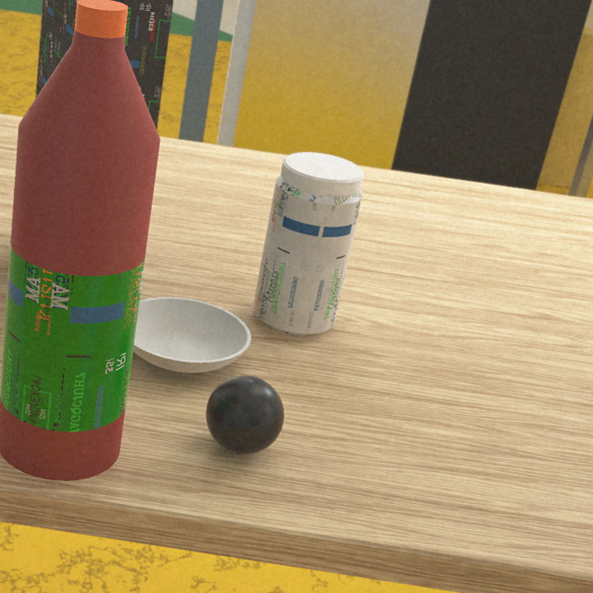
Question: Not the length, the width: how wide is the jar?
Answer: 73 millimeters

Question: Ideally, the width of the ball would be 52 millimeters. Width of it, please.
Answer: 55 millimeters

